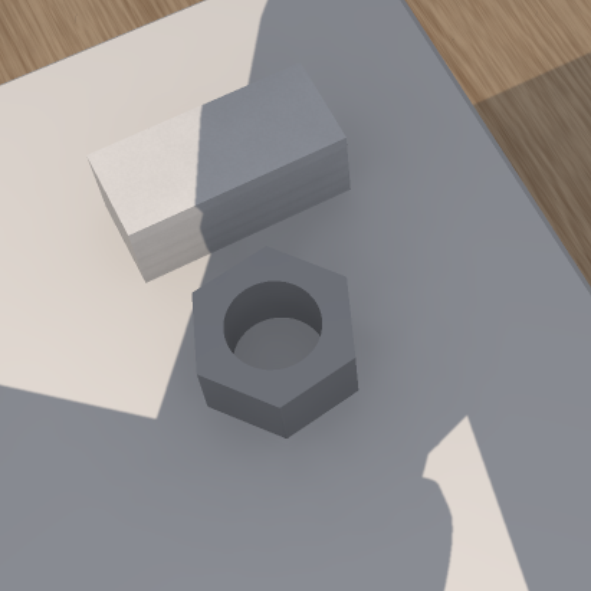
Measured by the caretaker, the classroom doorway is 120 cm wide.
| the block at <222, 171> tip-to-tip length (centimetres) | 6.1 |
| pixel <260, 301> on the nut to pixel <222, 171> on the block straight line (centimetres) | 3.4 |
